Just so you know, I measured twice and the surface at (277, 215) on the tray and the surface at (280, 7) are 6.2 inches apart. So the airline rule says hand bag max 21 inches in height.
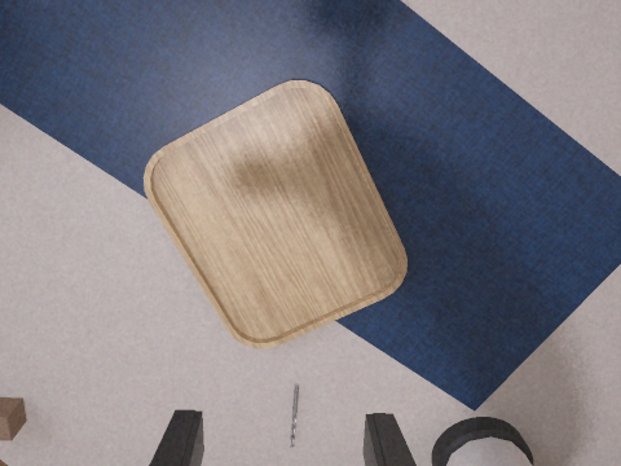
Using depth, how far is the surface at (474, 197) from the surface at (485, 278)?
roughly 2.9 inches
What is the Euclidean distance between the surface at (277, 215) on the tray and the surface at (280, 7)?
6.2 inches
